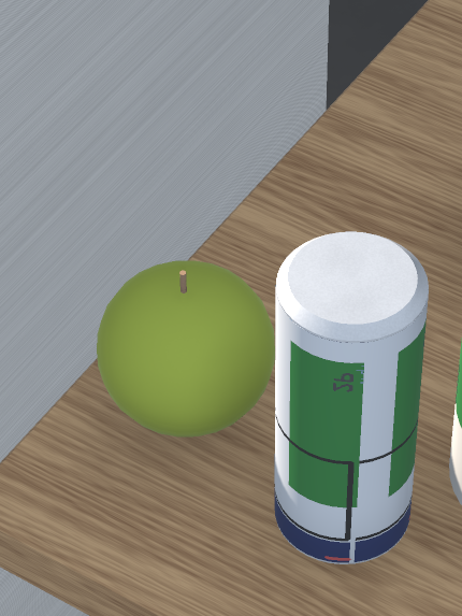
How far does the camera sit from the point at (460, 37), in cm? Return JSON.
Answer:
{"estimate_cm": 104.3}
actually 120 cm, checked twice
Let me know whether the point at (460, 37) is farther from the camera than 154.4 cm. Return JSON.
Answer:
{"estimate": false}
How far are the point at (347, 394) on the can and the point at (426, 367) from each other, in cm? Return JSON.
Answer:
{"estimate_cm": 17.5}
